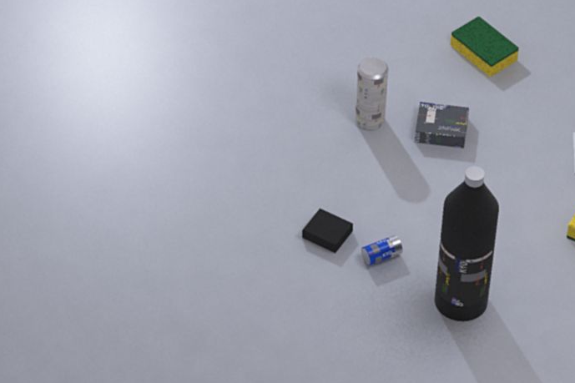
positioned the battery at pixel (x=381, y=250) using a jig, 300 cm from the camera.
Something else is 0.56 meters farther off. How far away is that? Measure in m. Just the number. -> 3.56
